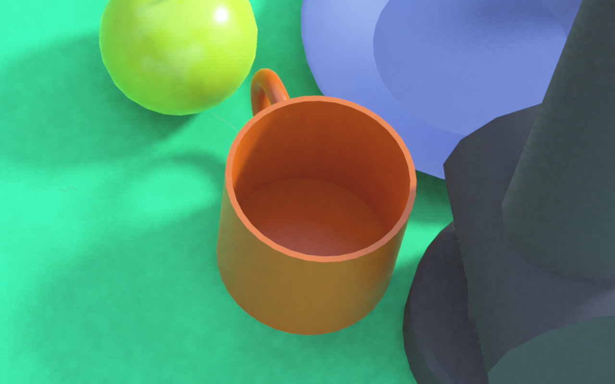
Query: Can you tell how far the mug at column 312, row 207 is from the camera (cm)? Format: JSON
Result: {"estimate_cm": 95}
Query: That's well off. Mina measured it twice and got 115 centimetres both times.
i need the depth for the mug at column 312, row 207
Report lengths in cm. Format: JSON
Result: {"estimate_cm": 115}
